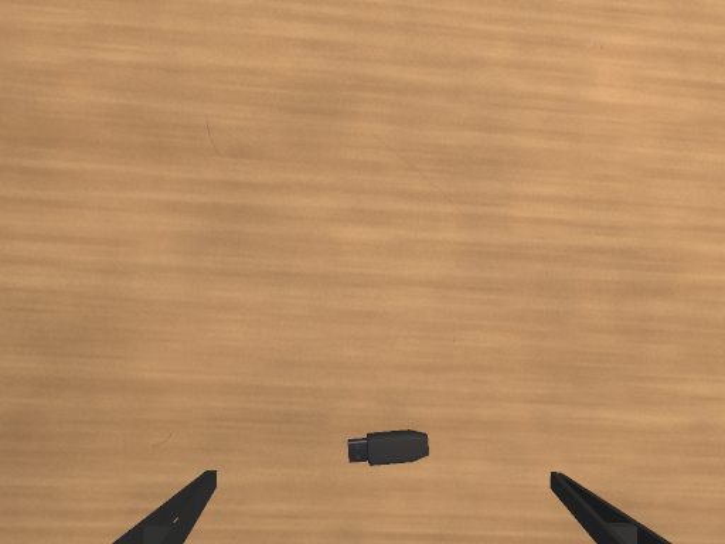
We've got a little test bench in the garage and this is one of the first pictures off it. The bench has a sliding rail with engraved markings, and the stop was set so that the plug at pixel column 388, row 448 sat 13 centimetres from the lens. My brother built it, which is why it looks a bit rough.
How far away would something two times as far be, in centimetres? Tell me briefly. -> That would be 26 centimetres.
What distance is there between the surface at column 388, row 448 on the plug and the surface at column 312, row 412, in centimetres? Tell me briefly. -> Straight line: 2.6 centimetres.
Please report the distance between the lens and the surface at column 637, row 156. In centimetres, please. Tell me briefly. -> The depth is 14.1 centimetres.
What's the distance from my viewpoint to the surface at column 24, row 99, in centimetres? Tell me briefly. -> 12.9 centimetres.
